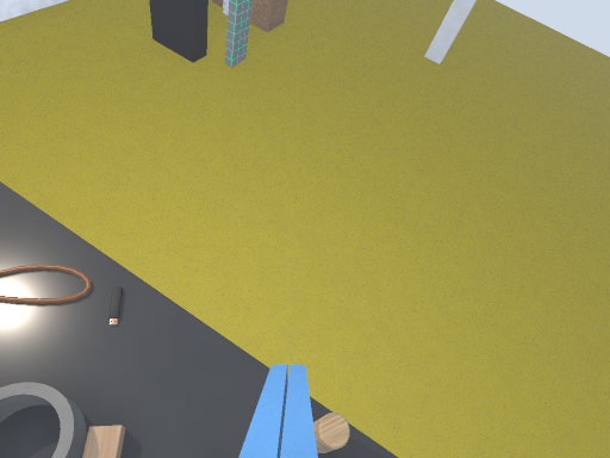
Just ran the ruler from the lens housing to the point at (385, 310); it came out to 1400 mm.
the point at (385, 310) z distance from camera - 1400 mm.
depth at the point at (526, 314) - 1548 mm.
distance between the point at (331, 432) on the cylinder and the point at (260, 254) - 1060 mm.
